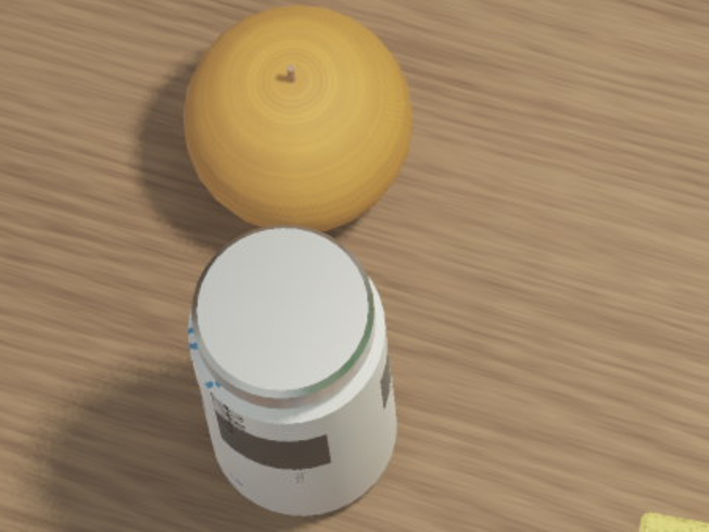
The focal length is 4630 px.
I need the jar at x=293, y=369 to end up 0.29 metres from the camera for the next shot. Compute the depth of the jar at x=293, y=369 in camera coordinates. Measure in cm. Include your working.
Real size ~ 6.0 cm
Edges: (201, 392), (386, 347)
Apparent size = sqrt((386 - 201)**2 + (392 - 347)**2) = 190 px
Depth = focal length * real size / apparent size = 4630 * 6.0 / 190 = 146.2 cm
